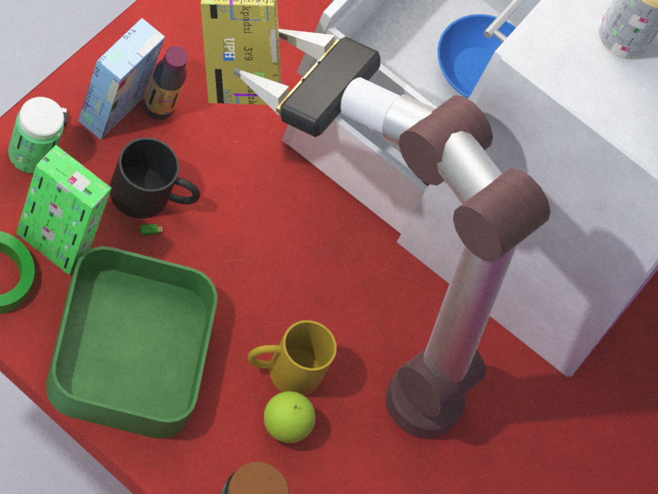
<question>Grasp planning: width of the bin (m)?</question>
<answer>Approx. 0.19 metres</answer>
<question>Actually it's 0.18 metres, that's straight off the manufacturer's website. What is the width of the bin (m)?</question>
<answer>0.18 metres</answer>
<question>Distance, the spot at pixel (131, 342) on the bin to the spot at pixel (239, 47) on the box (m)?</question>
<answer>Approx. 0.38 metres</answer>
